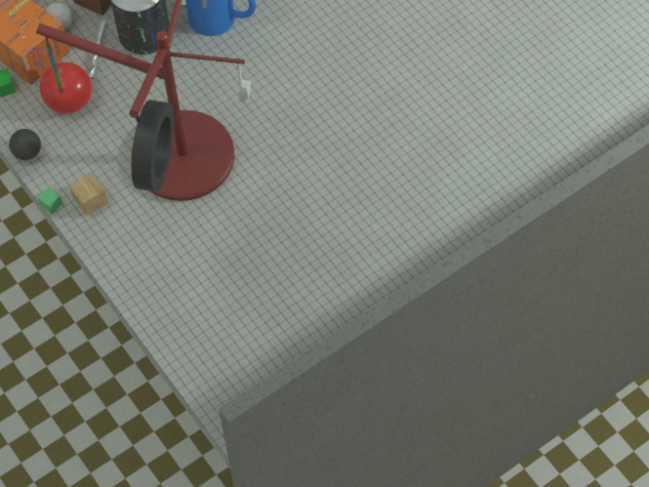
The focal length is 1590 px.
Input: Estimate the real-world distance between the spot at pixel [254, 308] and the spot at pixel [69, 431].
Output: 0.82 m
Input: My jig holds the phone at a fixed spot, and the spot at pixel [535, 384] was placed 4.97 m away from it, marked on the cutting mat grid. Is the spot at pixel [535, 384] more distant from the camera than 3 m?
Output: yep
